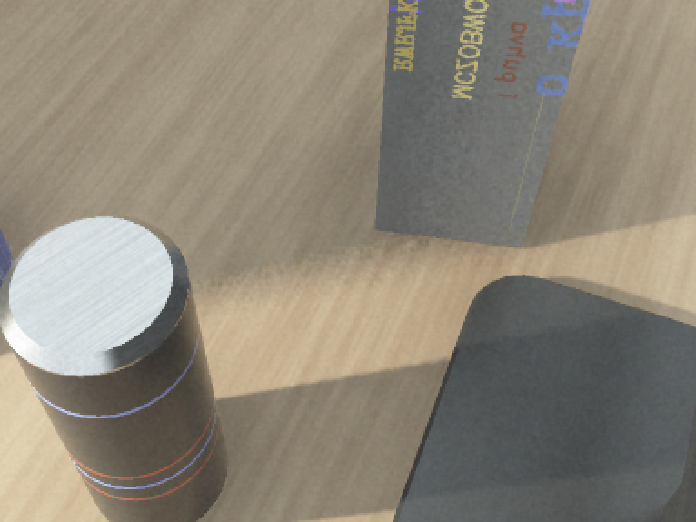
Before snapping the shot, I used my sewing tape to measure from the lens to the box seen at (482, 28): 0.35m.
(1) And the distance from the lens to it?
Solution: No need to estimate: it's 0.35m.
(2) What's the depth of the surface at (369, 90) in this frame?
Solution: 0.52m.
